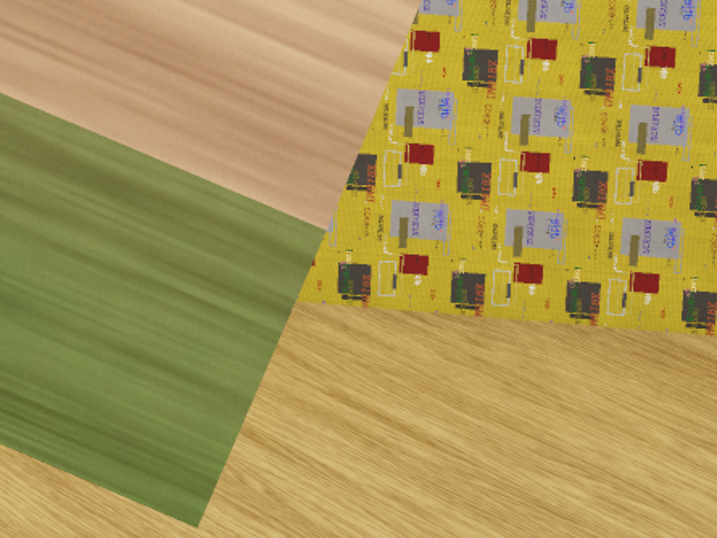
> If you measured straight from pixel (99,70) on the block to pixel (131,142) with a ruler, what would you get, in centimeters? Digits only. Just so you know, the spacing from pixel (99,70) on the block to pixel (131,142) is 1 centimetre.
1
